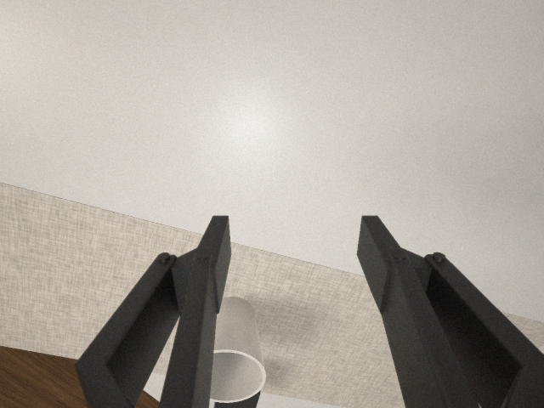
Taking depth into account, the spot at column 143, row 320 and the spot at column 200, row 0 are 22.5 cm apart.
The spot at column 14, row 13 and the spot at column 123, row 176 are 13.6 cm apart.
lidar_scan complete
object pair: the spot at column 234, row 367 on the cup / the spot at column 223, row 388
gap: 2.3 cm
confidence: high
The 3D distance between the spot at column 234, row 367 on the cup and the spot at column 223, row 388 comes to 2.3 cm.
